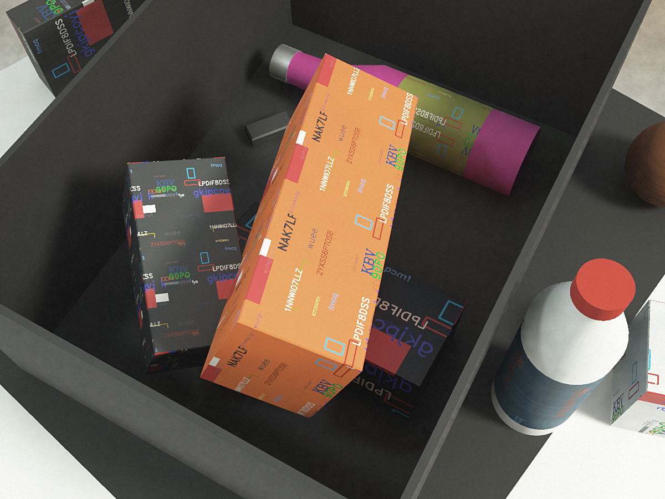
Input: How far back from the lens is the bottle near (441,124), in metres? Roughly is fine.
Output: The bottle near (441,124) sits about 0.6 m away.
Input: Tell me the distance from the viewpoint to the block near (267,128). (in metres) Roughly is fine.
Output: Roughly 0.66 m.
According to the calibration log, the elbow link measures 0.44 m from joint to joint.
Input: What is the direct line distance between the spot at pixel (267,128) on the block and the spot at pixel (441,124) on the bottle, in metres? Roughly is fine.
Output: Looks like 0.15 m.
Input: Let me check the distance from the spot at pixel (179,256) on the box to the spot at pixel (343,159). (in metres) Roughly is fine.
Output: 0.11 m
